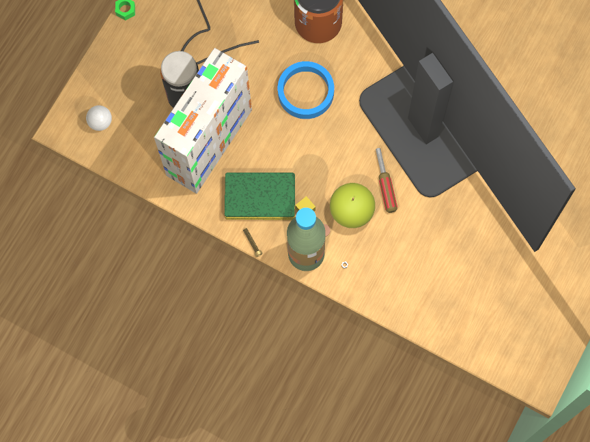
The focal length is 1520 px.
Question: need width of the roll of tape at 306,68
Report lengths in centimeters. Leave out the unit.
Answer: 9

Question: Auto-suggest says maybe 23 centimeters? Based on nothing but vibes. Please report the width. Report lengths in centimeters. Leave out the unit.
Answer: 9

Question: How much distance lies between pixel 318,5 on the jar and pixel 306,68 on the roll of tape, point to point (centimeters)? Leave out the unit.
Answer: 14

